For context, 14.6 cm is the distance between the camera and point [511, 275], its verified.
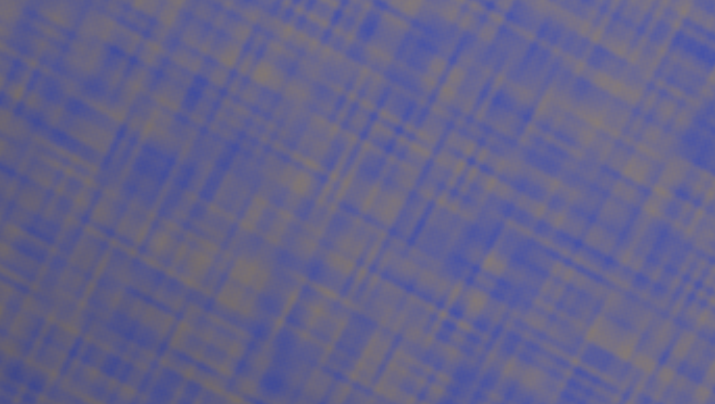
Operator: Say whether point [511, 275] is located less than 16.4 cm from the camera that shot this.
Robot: yes
